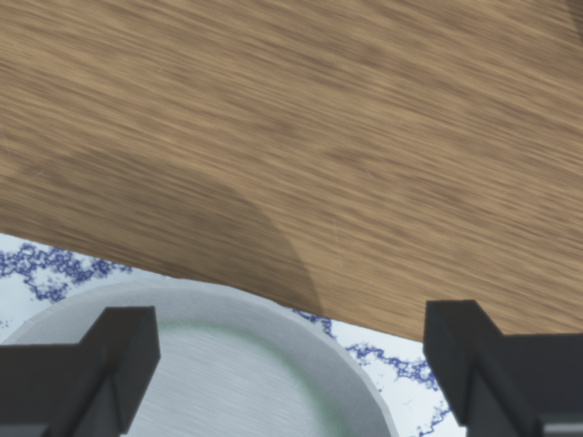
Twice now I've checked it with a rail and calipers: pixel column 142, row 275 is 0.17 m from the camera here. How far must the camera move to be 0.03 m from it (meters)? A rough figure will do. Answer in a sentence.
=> It works out to 0.14 m.
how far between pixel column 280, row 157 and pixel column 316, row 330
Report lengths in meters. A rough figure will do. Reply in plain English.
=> Straight-line distance, pixel column 280, row 157 to pixel column 316, row 330: 0.06 m.
